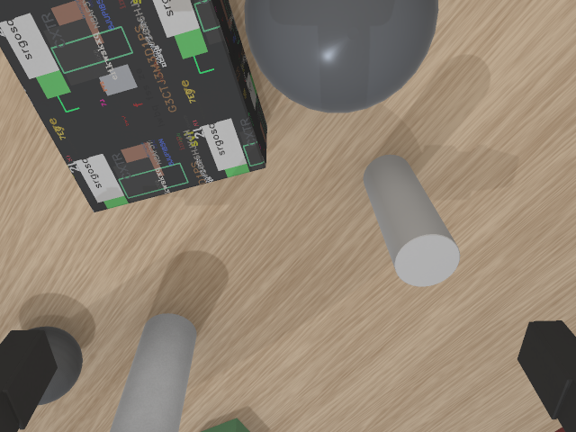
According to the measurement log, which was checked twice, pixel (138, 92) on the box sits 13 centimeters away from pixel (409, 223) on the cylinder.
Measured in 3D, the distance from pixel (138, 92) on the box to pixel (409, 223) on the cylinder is 13 centimeters.
